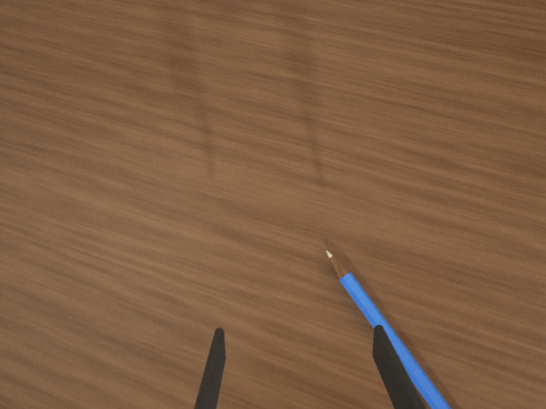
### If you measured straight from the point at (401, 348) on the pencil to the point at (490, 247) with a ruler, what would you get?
about 8.8 centimeters

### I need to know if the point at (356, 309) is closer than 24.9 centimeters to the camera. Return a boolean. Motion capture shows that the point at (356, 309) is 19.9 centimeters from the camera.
true

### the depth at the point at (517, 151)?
about 22.7 centimeters

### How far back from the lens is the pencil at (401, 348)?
about 18.3 centimeters

